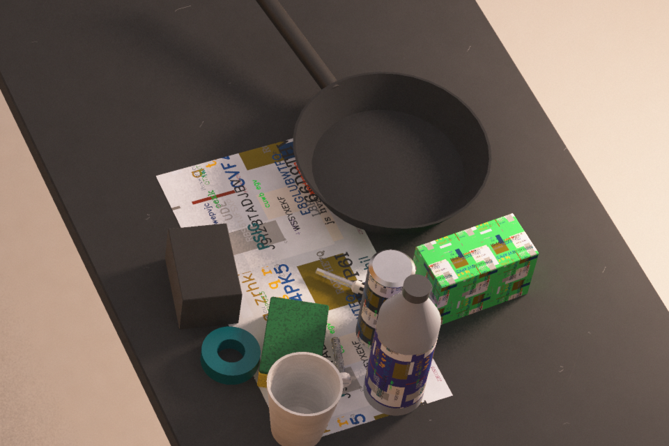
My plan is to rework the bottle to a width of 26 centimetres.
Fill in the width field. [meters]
about 0.07 meters

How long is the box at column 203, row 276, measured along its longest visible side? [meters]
about 0.12 meters

